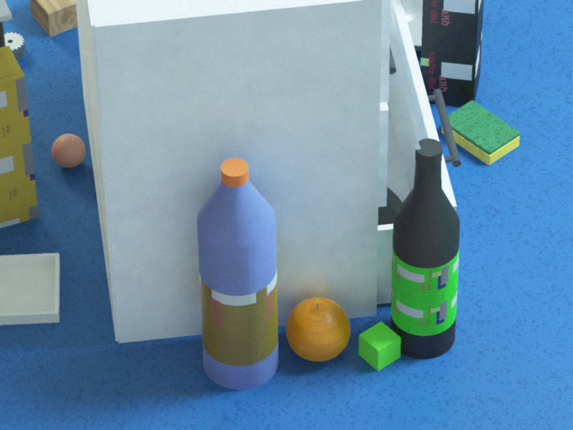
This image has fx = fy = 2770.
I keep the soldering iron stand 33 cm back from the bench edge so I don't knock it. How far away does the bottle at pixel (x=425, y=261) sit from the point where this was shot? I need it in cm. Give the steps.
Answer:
Real size ≈ 7.5 cm
Edges: (392, 248), (459, 249)
Size in pixels = sqrt((459 - 392)^2 + (249 - 248)^2) = 67 px
Distance from the camera = focal length * real size / size in pixels = 2770 * 7.5 / 67 = 310.1 cm
